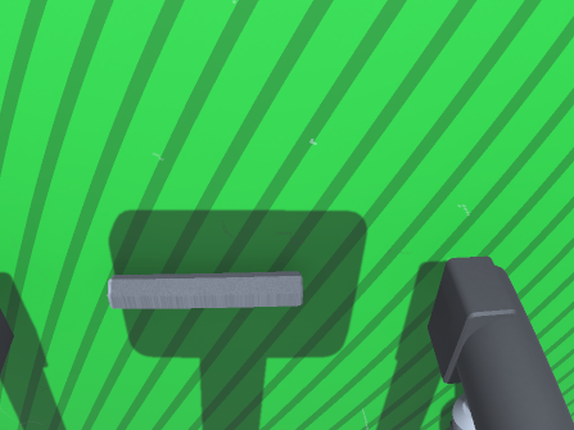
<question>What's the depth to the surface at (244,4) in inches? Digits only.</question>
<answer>2.9</answer>
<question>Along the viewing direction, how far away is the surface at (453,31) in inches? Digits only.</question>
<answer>3.1</answer>
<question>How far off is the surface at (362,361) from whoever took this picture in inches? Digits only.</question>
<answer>5.1</answer>
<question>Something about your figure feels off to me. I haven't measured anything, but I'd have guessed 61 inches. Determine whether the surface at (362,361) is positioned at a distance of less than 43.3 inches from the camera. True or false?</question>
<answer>True.</answer>
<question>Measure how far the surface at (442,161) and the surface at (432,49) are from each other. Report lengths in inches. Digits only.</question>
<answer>0.9</answer>
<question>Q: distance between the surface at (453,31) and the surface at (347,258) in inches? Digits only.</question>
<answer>2</answer>
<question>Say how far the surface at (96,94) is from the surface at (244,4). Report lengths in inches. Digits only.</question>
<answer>1.1</answer>
